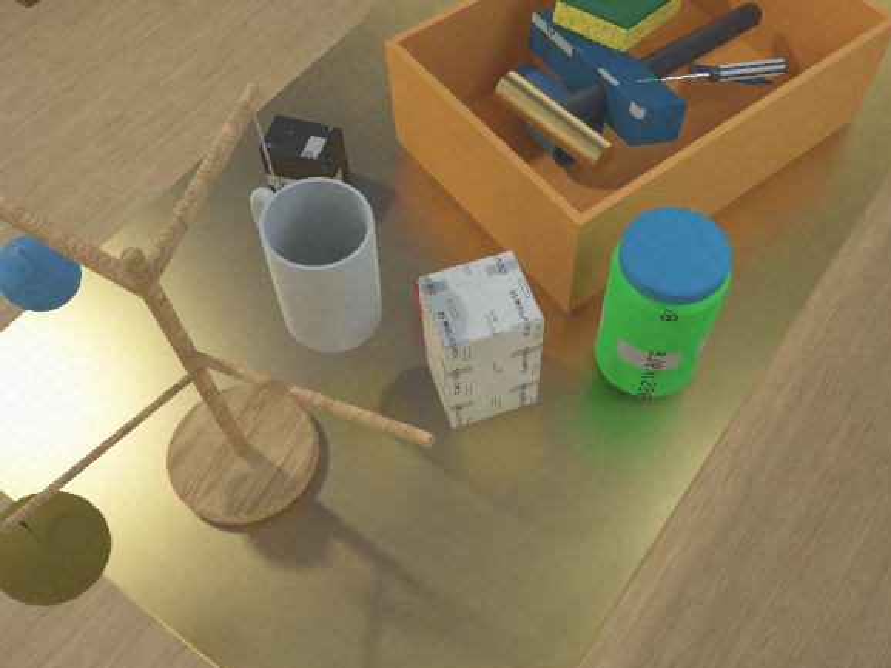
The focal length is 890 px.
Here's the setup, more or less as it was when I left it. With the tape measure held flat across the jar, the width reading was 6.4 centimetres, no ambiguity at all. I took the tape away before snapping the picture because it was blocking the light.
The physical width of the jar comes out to 6.4 centimetres.
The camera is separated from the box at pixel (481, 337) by 47.9 centimetres.
